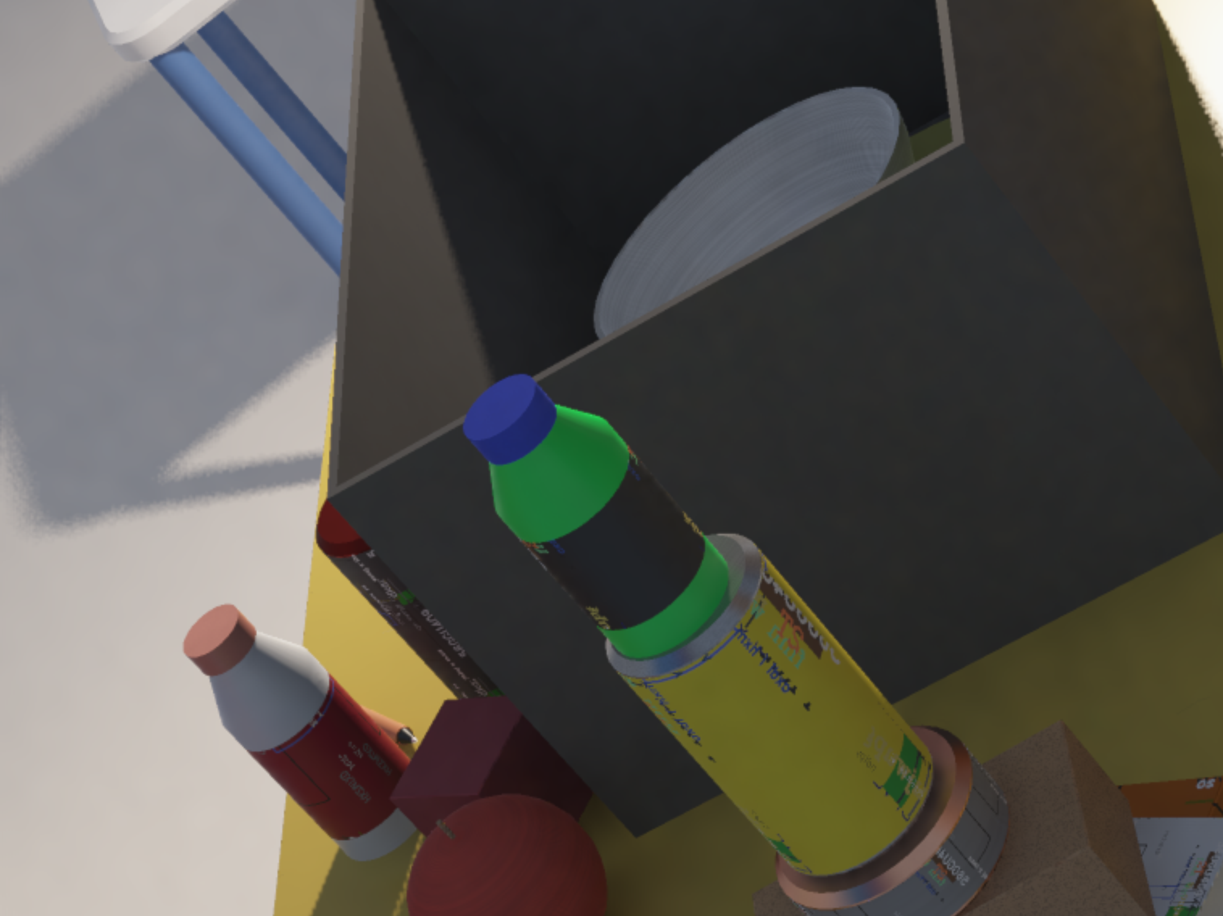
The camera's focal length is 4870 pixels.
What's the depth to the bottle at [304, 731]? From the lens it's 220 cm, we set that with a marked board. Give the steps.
Depth ≈ 220.0 cm (given)
There's nothing to calculate: the depth is 220.0 cm.
